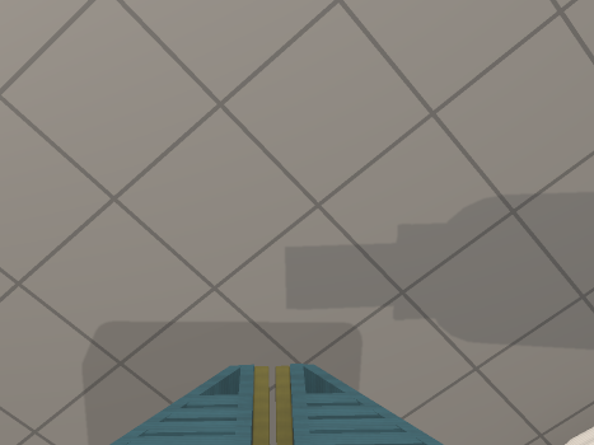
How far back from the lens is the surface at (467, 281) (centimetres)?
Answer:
Around 17 cm
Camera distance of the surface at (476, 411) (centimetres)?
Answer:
Around 19 cm
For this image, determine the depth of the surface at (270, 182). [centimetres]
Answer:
Around 15 cm
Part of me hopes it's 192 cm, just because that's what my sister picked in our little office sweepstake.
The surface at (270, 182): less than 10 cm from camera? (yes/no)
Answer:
No
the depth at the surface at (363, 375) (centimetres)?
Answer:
Around 18 cm
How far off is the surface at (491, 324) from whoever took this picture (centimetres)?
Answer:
Around 17 cm
